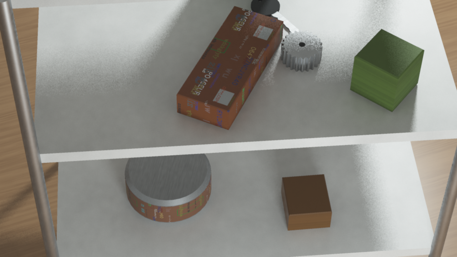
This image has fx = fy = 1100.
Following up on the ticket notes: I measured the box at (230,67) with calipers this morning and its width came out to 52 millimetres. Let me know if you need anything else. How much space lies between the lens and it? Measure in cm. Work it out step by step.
Actual size = 5.2 cm (given)
Edges: (204, 51), (256, 82)
Apparent size = sqrt((256 - 204)^2 + (82 - 51)^2) = 61 px
Distance from the camera = focal length * actual size / apparent size = 1100 * 5.2 / 61 = 93.8 cm
